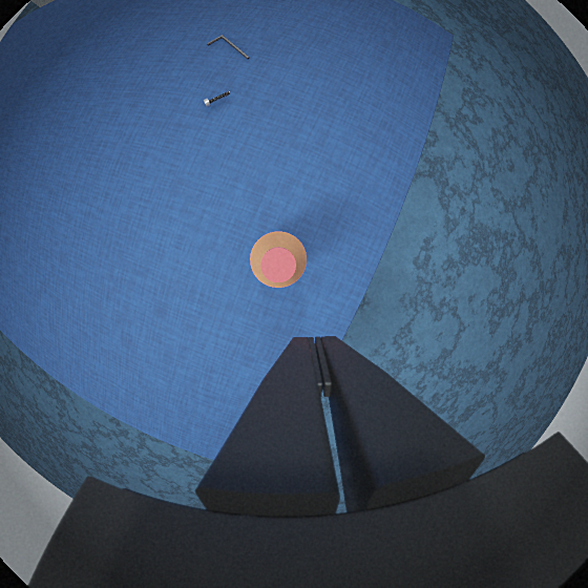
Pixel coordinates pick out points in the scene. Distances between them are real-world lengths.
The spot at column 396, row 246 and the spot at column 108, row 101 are 110.9 centimeters apart.
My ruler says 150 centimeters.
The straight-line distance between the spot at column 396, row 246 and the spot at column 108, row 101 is 150 centimeters.
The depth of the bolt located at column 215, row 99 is 36.3 centimeters.
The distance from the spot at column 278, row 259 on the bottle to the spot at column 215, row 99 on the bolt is 38.4 centimeters.
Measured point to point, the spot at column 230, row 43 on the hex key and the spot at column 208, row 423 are 93 centimeters apart.
